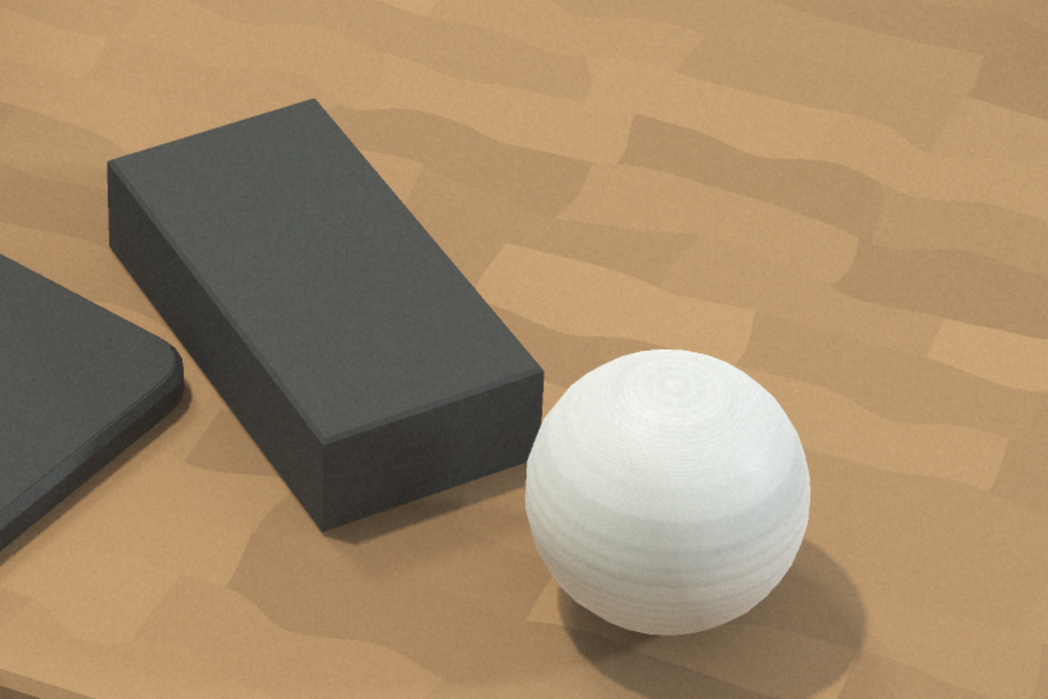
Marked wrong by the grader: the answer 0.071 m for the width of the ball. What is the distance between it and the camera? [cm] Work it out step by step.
True size ≈ 4.8 cm
Endpoints: (525, 492), (809, 492)
Size in the image = 809 - 525 = 284 px
Focal length ≈ 4360 px
Distance from the camera = focal length · true size / size in the image = 4360 · 4.8 / 284 = 73.7 cm
